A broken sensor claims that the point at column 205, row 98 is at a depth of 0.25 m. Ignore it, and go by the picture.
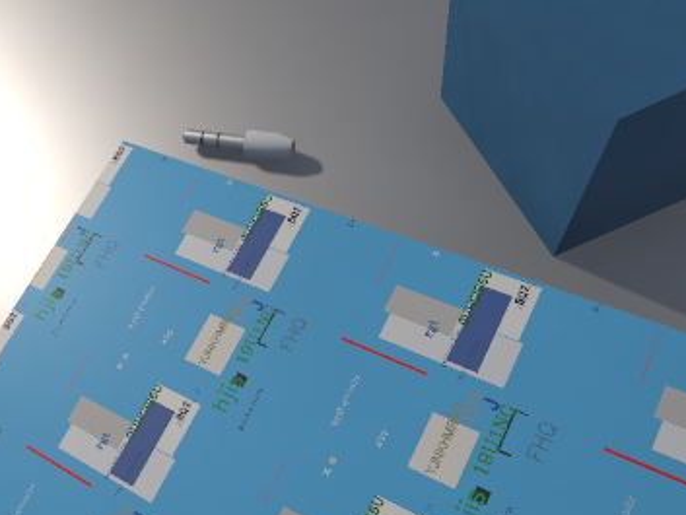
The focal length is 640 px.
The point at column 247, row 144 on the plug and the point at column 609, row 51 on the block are 0.13 m apart.
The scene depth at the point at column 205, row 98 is 0.3 m.
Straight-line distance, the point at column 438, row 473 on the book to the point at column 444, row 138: 0.14 m.
